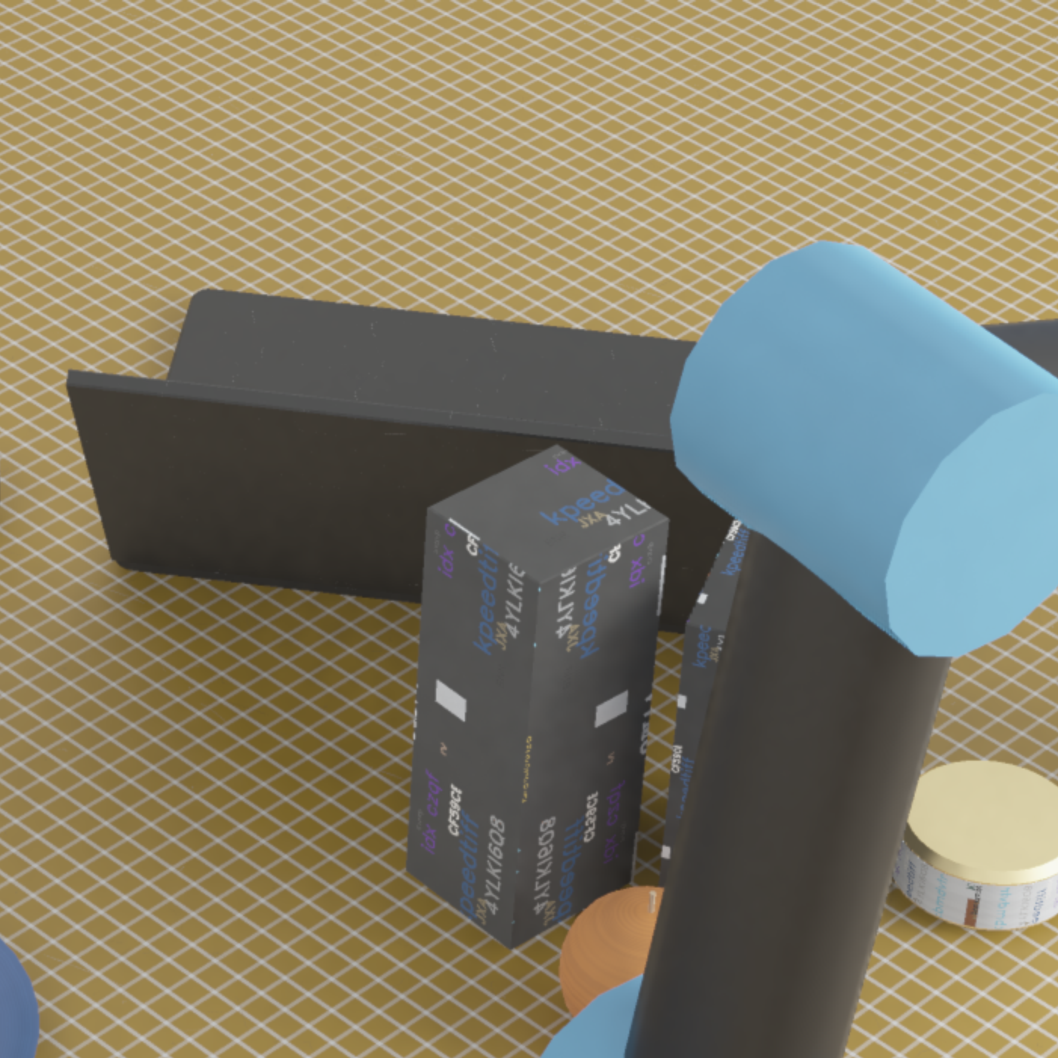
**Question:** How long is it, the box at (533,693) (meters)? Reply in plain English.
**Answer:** The span of the box at (533,693) along its longest direction is 0.22 m.

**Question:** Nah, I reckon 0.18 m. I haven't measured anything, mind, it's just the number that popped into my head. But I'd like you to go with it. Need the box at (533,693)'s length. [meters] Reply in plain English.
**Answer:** The overall length of the box at (533,693) works out to 0.22 m.

